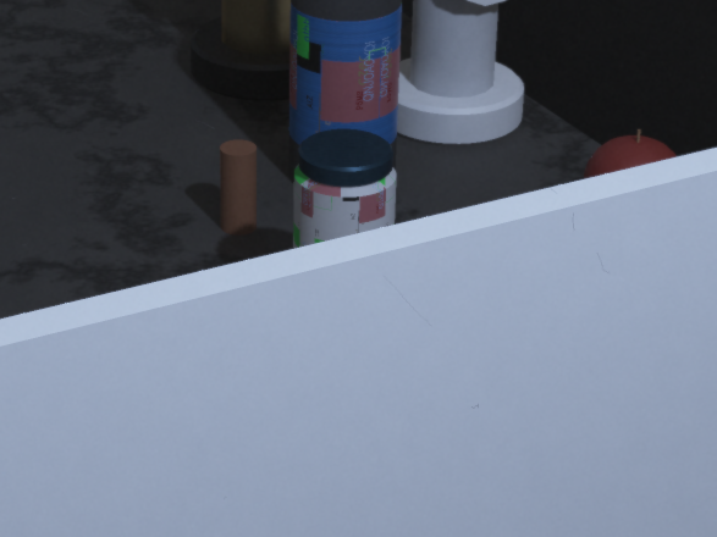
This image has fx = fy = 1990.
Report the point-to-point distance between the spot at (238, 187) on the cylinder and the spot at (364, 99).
12.6 cm or so.
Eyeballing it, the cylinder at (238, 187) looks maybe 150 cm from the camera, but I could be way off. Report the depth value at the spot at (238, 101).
It's 177.4 cm away.
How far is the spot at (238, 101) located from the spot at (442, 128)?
About 19.7 cm apart.
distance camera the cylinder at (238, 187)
Approximately 153.5 cm.
